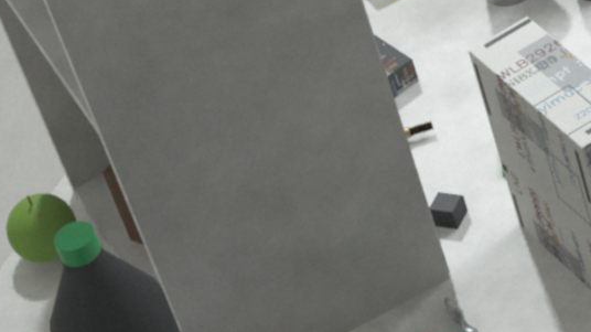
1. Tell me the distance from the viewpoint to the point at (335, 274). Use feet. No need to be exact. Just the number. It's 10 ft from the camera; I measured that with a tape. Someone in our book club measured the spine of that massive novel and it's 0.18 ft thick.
10
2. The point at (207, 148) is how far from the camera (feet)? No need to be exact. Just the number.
9
